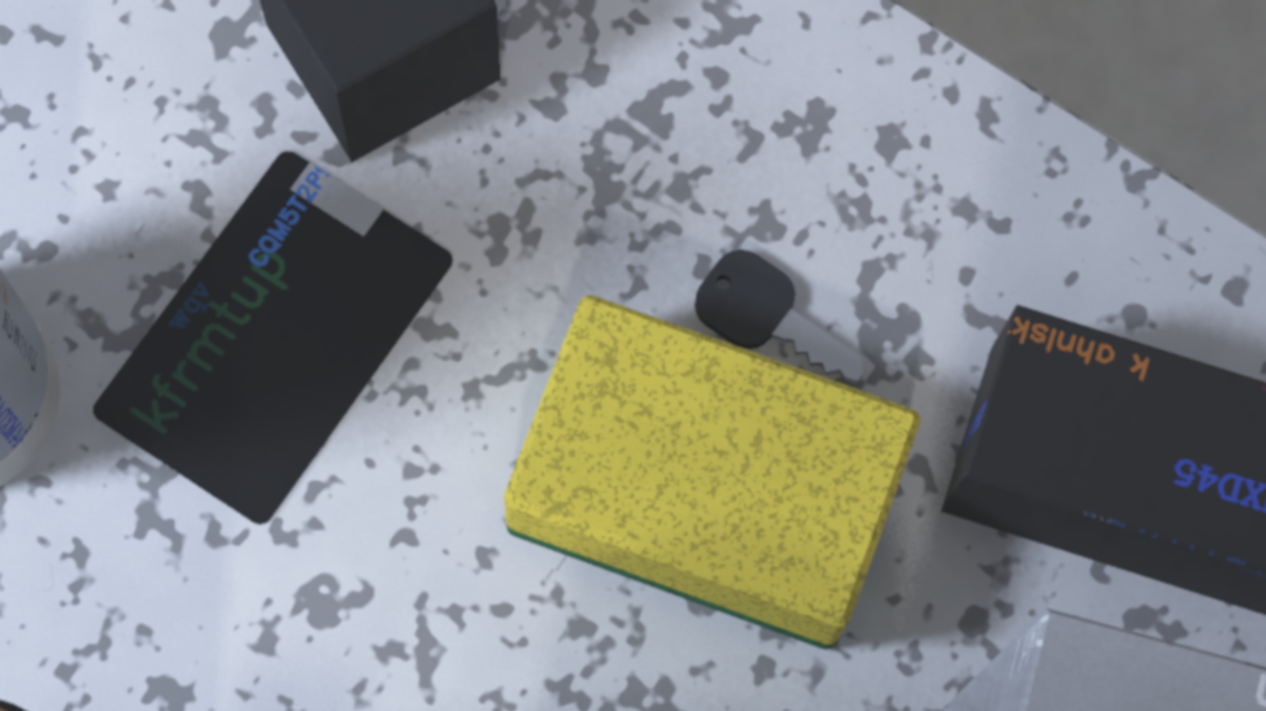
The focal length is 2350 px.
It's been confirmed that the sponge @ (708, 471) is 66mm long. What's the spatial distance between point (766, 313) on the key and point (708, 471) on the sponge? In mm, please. 45 mm
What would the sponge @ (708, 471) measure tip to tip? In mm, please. 66 mm
